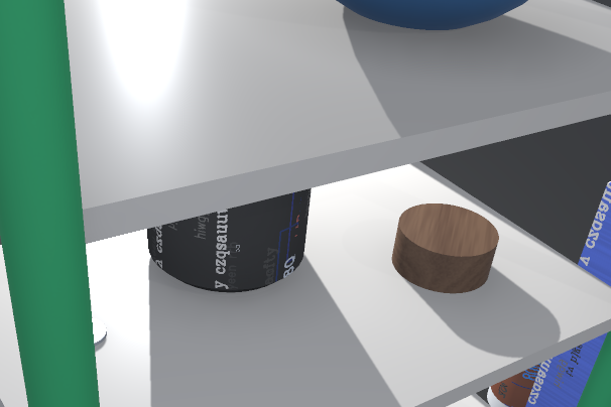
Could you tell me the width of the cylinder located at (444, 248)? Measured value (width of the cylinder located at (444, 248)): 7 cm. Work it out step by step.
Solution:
Real size = 7.0 cm, as given
Answer: 7.0 cm
